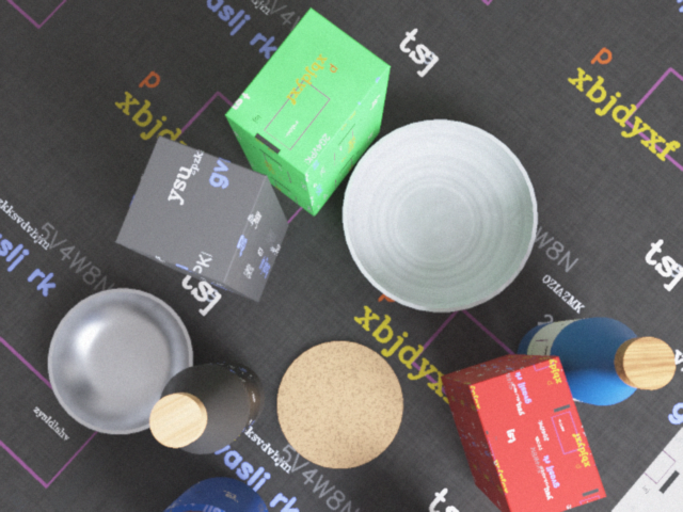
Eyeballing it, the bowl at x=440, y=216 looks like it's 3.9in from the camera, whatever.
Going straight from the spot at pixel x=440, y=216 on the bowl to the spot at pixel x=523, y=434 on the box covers 9.3in.
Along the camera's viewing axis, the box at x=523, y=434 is 21.8in out.
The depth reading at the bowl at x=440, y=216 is 28.9in.
